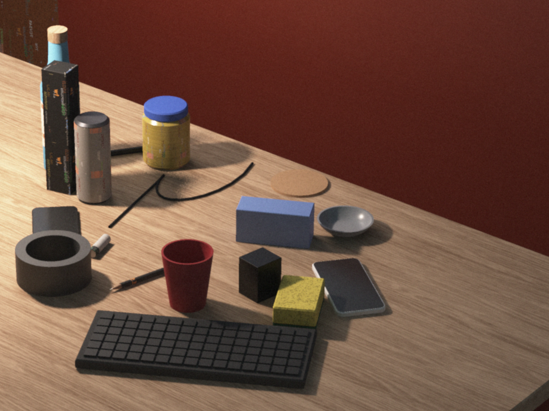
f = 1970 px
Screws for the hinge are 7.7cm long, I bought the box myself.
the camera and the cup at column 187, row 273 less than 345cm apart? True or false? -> true
